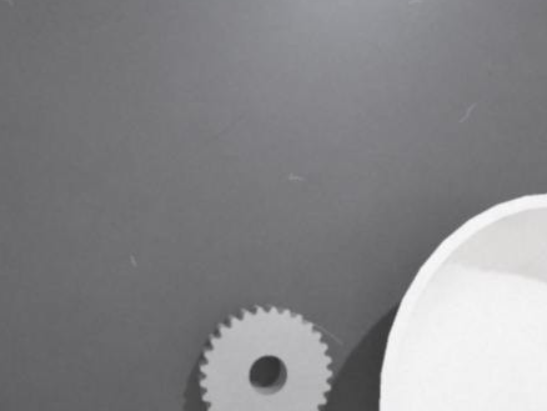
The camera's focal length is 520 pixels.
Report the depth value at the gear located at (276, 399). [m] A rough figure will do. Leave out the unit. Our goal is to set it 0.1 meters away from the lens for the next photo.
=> 0.12
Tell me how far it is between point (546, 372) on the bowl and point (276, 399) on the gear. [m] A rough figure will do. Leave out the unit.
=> 0.08
